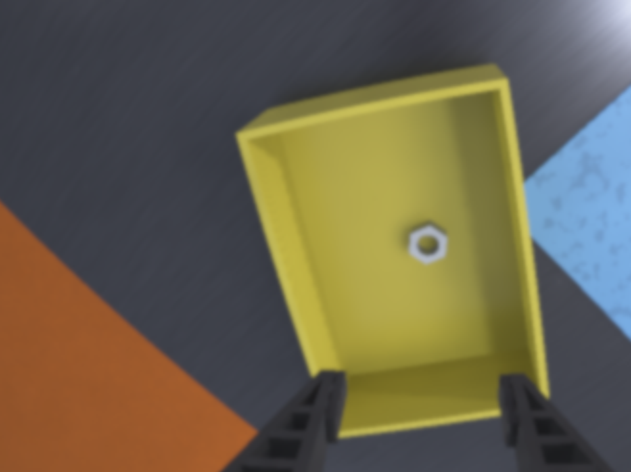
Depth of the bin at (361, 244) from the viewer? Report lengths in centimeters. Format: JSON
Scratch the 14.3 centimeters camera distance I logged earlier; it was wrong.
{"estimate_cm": 46.1}
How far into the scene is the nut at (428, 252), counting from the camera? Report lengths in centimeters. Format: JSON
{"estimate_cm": 44.6}
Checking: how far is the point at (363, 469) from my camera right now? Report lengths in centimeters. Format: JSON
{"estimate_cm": 54.8}
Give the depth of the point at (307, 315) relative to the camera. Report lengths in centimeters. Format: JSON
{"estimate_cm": 42.5}
